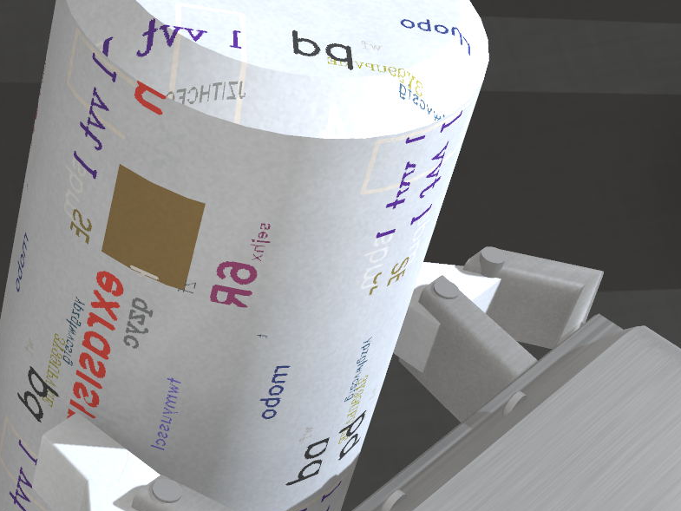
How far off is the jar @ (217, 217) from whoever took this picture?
Roughly 12 inches from the viewpoint.

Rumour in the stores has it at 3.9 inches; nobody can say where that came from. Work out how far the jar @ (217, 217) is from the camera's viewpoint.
Somewhere near 12 inches.

